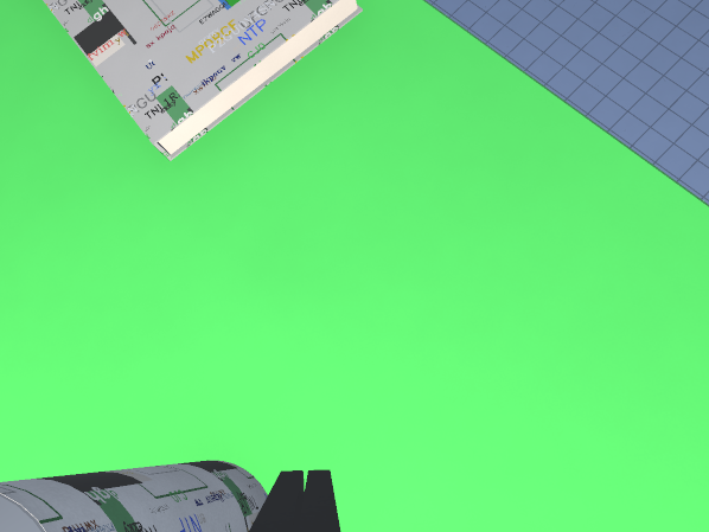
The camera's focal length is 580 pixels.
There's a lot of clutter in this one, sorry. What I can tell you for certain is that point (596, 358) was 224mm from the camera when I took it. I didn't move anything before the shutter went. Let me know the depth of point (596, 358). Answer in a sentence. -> The range from the camera to point (596, 358) is 224mm.
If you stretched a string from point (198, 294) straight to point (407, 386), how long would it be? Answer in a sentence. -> The direct distance between point (198, 294) and point (407, 386) works out to 100mm.
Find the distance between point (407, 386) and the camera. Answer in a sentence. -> Point (407, 386) has a depth from the camera of 233mm.
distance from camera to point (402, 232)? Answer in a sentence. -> The z-distance from the camera to point (402, 232) is 251mm.
